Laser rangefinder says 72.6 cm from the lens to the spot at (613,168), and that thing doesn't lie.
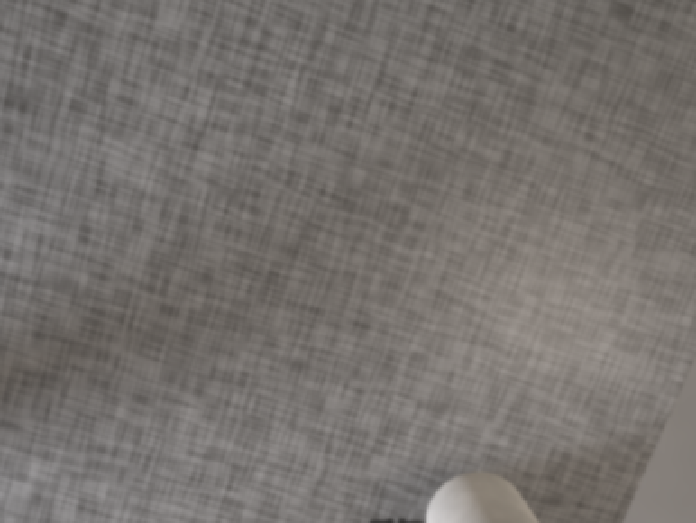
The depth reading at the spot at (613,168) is 72.6 cm.
